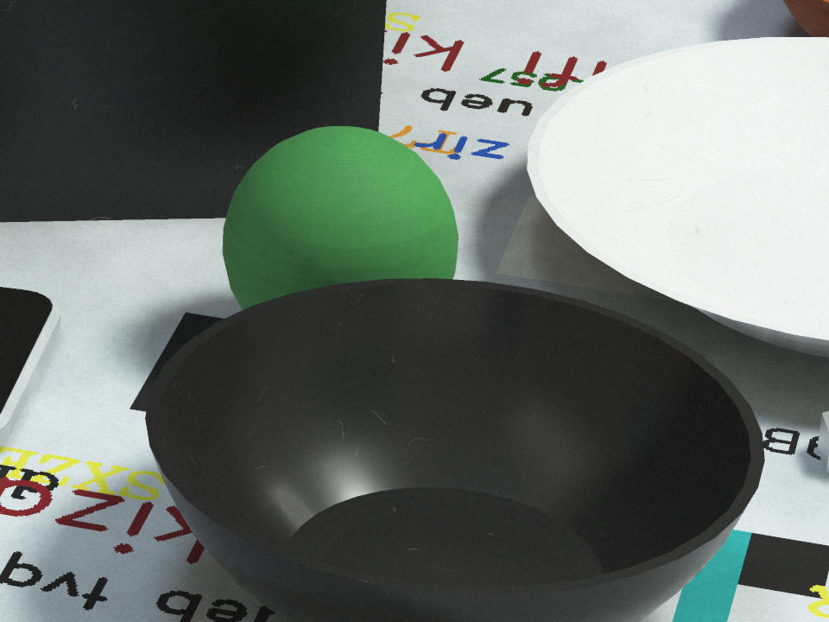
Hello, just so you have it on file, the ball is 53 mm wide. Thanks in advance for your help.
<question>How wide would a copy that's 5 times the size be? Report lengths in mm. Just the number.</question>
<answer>265</answer>
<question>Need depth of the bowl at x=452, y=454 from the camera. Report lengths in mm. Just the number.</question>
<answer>871</answer>
